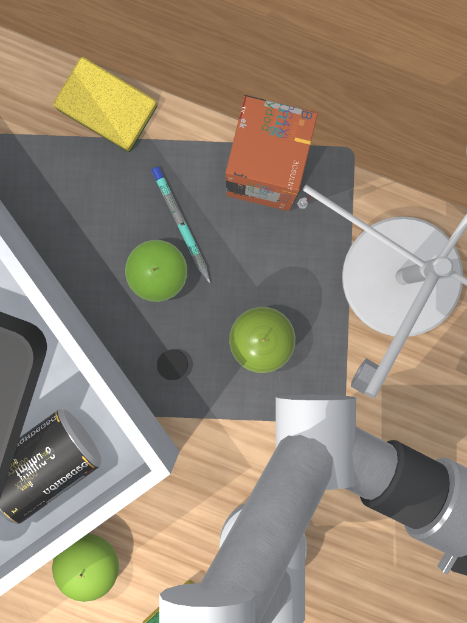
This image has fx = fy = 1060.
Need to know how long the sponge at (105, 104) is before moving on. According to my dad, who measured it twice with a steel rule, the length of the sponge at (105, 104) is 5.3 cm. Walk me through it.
Real size = 5.3 cm (given)
Answer: 5.3 cm
